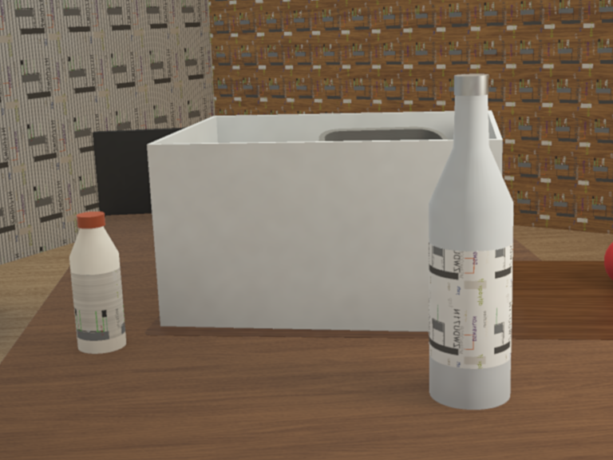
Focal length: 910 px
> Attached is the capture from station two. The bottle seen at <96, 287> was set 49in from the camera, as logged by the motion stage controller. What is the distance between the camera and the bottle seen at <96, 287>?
49in
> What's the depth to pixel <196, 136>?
60.5in
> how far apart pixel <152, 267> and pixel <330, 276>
20in
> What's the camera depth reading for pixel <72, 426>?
40.8in
